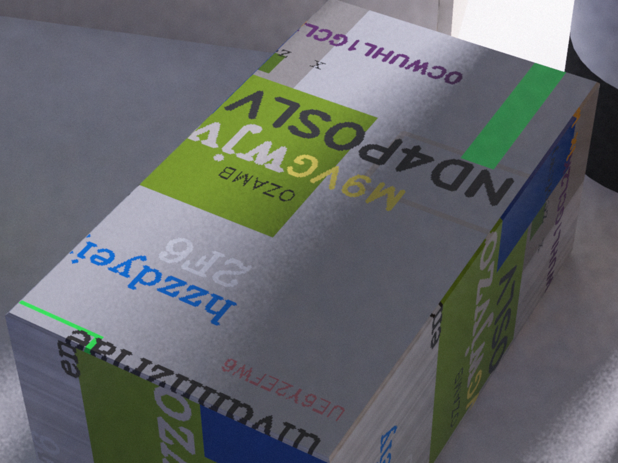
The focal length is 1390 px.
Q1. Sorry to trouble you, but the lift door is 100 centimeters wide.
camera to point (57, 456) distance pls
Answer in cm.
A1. 36.2 centimeters

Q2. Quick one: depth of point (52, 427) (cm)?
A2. 35.3 centimeters

